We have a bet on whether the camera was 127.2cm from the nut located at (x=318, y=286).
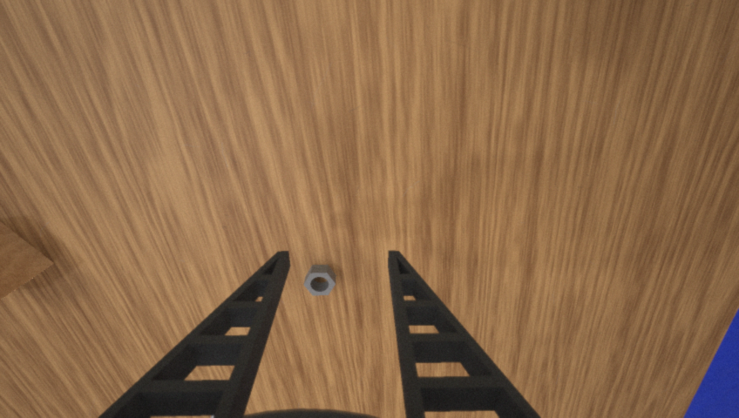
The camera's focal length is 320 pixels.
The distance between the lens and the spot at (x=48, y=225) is 17.1cm.
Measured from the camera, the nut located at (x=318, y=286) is 19.2cm away.
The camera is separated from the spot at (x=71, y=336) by 20.3cm.
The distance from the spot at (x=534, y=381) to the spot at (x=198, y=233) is 25.9cm.
